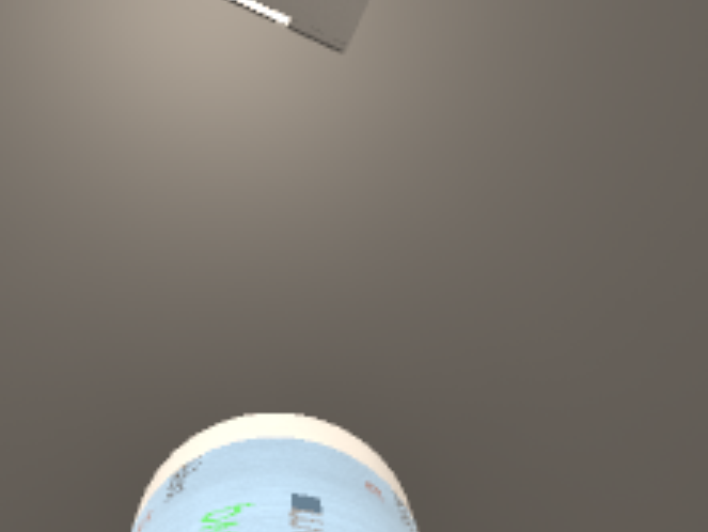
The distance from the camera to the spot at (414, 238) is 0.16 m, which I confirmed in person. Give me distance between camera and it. 0.16 m
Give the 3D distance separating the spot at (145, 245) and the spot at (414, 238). ~0.04 m
